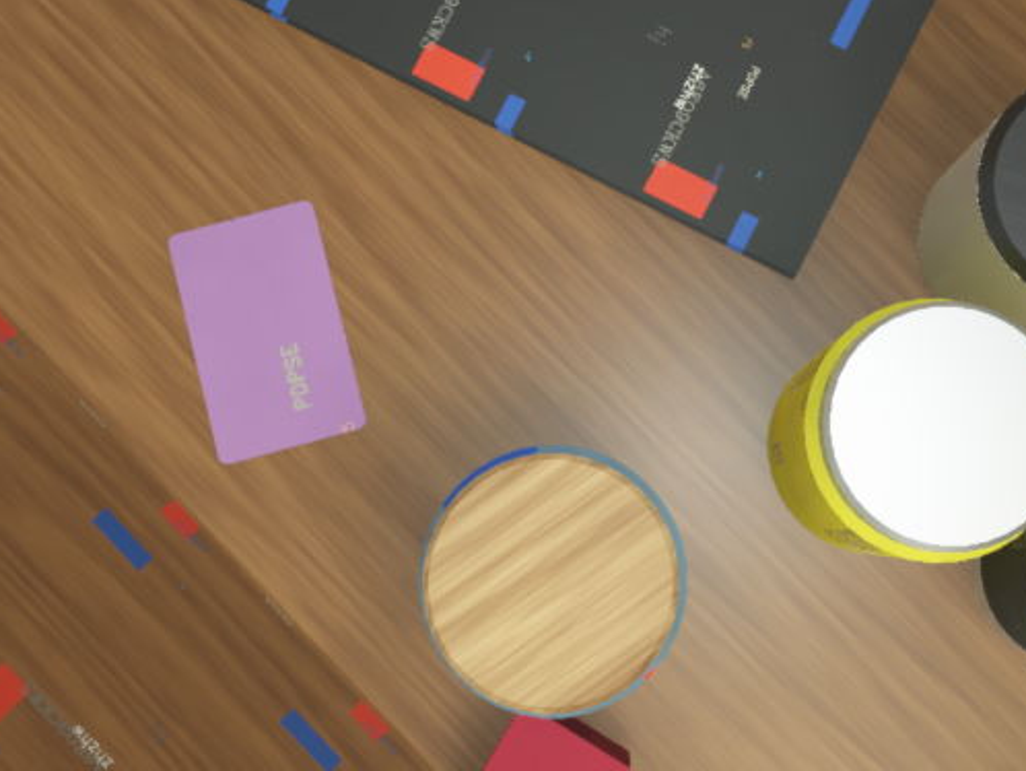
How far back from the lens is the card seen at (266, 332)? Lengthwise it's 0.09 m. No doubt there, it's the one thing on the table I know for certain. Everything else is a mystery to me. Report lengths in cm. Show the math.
Actual size = 9.0 cm (from the question)
Edges: (237, 219), (294, 445)
Apparent size = √((294 − 237)² + (445 − 219)²) = 233 px
Focal length ≈ 1650 px
Distance from the camera = focal length × actual size / apparent size = 1650 × 9.0 / 233 = 63.7 cm
